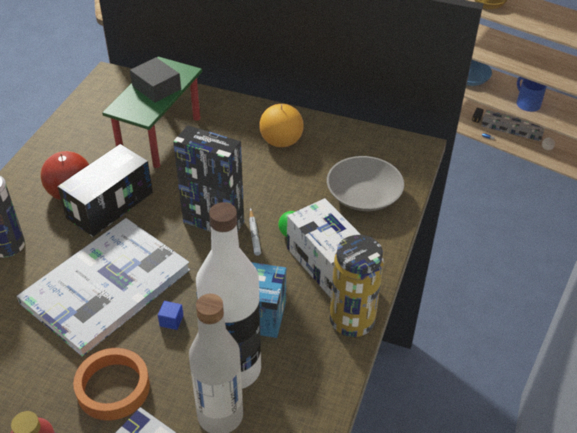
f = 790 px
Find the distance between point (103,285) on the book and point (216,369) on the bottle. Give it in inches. 12.6 in
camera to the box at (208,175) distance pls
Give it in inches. 46.1 in
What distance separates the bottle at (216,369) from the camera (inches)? 35.8 in
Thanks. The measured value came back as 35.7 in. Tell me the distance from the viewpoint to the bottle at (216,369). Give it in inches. 35.7 in
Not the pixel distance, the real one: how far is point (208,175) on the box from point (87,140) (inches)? 13.9 in
